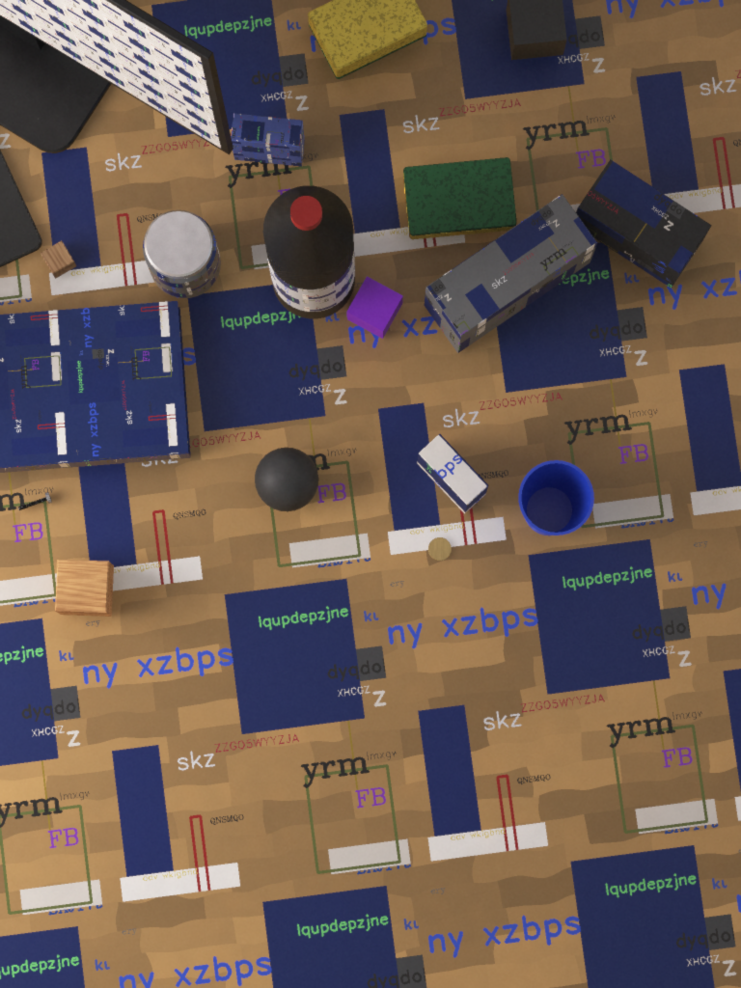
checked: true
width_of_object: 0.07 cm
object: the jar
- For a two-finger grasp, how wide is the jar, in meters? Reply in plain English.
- It looks closer to 0.07 m, so I'd double-check that 0.07 cm.
